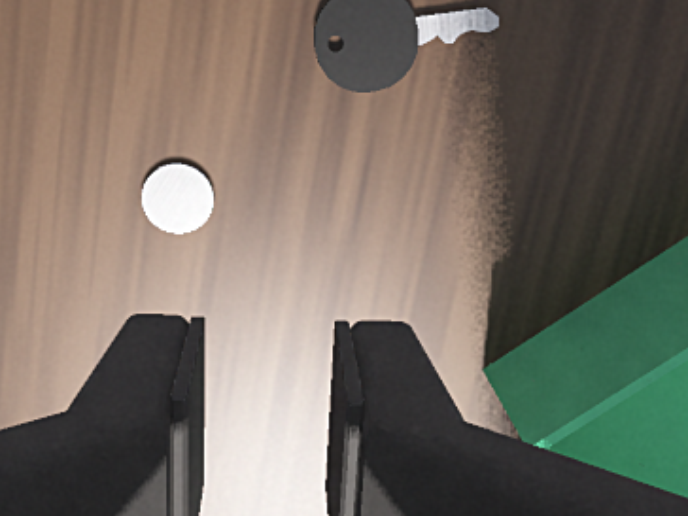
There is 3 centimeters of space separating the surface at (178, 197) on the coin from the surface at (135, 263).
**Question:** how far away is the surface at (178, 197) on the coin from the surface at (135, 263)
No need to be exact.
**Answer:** 3 centimeters

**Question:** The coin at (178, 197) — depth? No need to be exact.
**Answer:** 28 centimeters

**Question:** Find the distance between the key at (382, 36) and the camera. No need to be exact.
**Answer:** 26 centimeters

